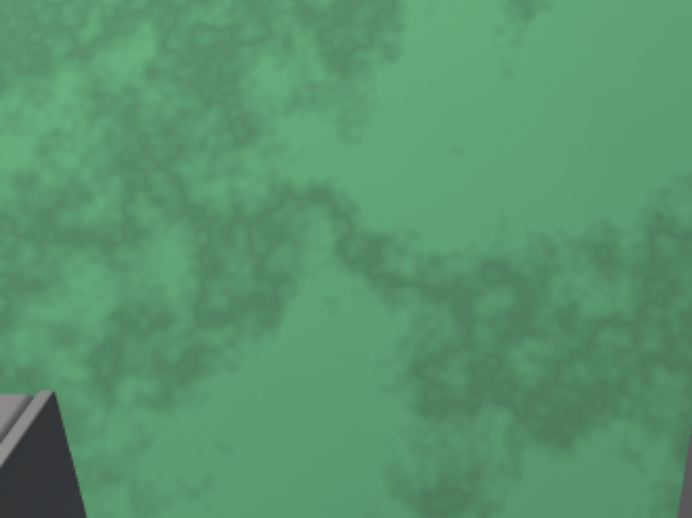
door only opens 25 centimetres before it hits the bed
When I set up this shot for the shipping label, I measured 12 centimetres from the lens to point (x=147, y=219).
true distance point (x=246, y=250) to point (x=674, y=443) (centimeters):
6
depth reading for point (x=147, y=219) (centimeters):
12
